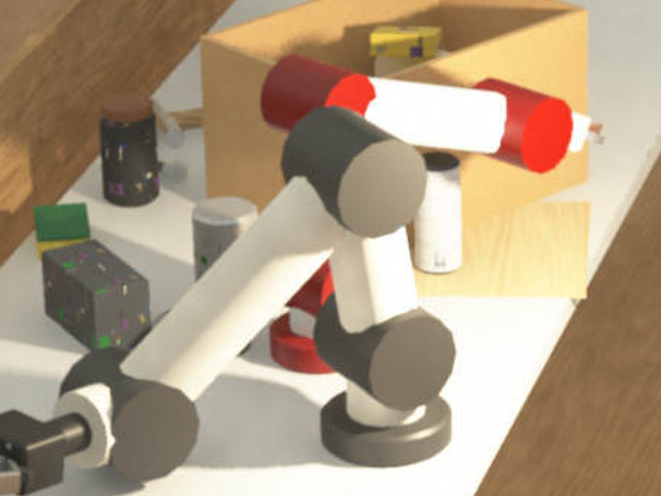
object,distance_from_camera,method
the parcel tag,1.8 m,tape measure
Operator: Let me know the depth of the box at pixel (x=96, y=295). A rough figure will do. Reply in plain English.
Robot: 4.3 m, roughly.
